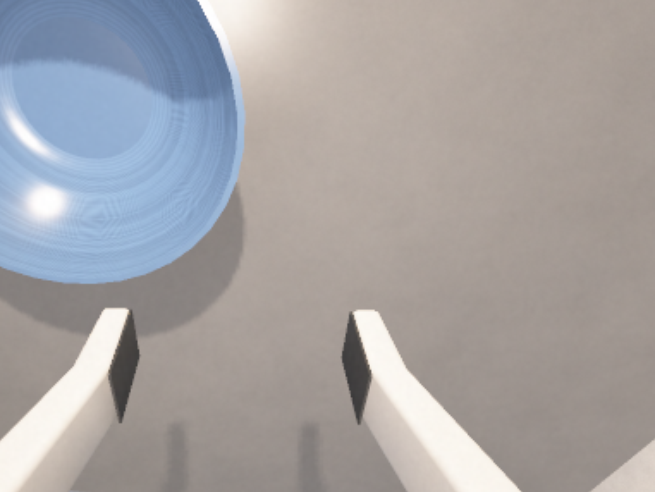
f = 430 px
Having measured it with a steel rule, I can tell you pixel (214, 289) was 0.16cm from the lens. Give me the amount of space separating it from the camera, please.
It looks closer to 27.2cm, so I'd double-check that 0.16cm.
